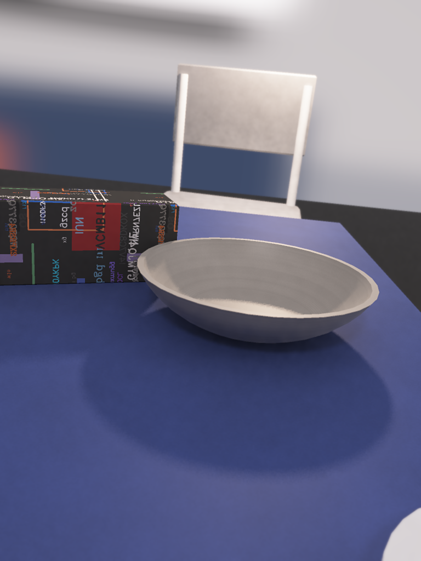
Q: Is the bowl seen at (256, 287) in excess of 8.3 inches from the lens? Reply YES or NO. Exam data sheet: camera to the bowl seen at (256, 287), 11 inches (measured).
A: YES
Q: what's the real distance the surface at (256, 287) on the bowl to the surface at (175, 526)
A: About 6.7 inches
